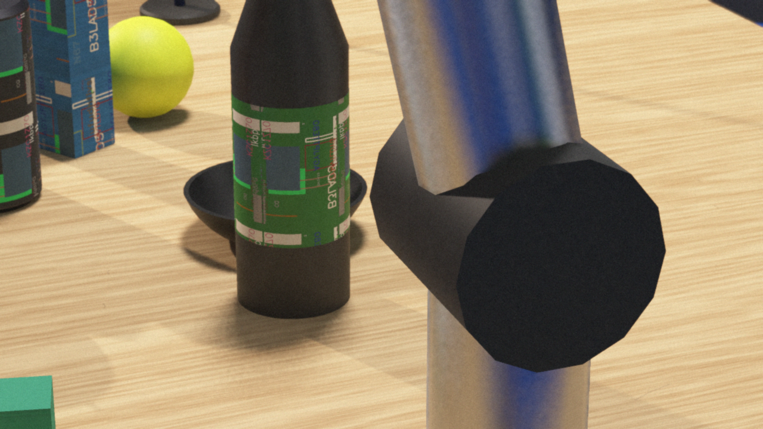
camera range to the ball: 1.24 meters
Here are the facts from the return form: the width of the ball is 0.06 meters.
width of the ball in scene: 0.06 meters
